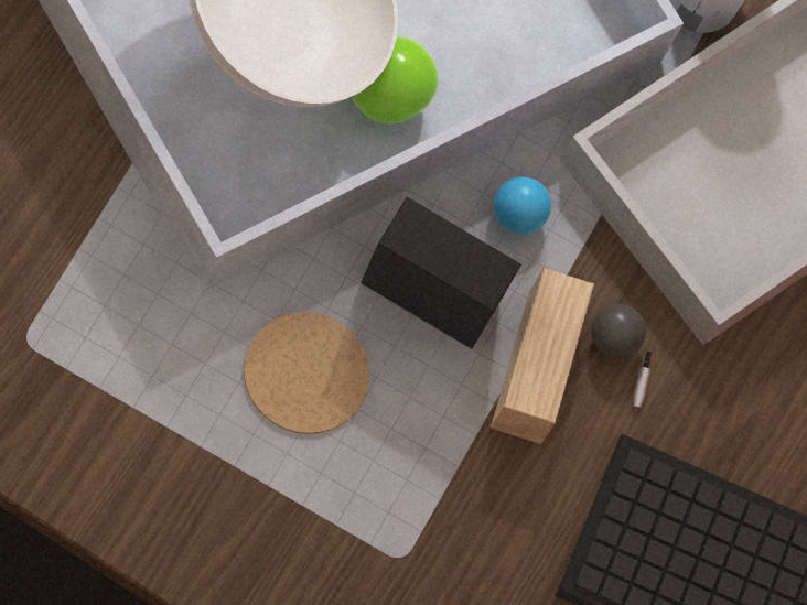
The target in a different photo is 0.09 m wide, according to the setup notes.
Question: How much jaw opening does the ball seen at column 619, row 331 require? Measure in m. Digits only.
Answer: 0.04

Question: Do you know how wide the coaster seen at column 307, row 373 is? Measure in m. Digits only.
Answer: 0.09

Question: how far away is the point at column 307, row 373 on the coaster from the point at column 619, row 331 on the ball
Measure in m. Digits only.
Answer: 0.23

